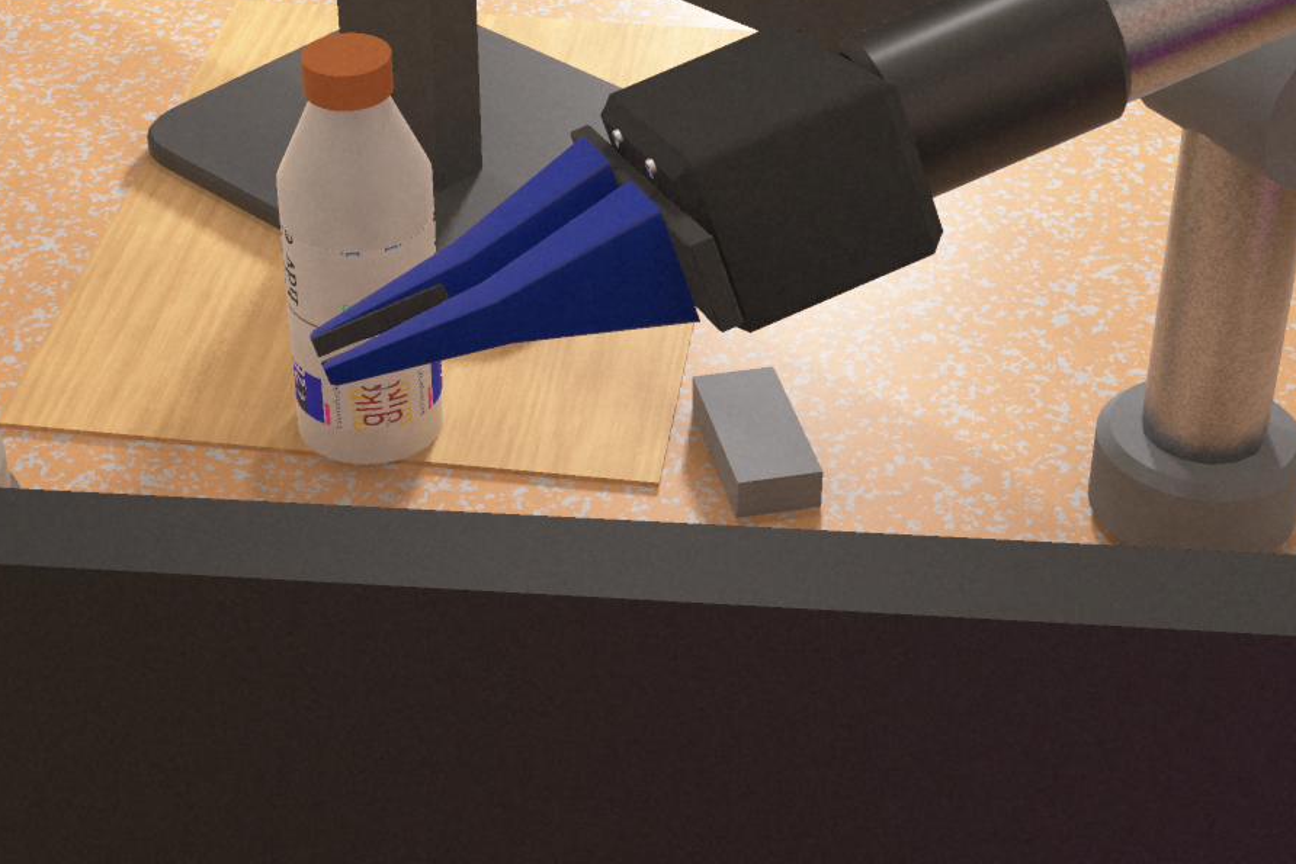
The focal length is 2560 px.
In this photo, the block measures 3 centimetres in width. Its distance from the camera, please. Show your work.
Physical span = 3.0 cm (from the question)
Edges: (712, 459), (799, 423)
Span in the image = √((799 - 712)² + (459 - 423)²) = 94 px
Distance = focal length · physical span / span in the image = 2560 · 3.0 / 94 = 81.7 cm
